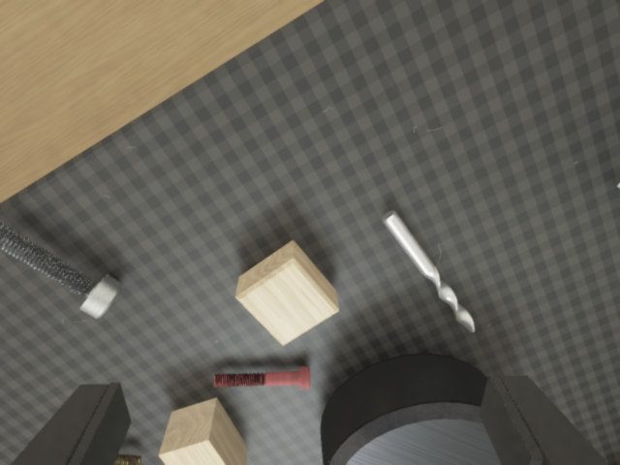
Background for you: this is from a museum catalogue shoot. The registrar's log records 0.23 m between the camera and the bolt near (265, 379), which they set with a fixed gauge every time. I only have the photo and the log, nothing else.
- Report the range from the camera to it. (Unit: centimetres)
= 23
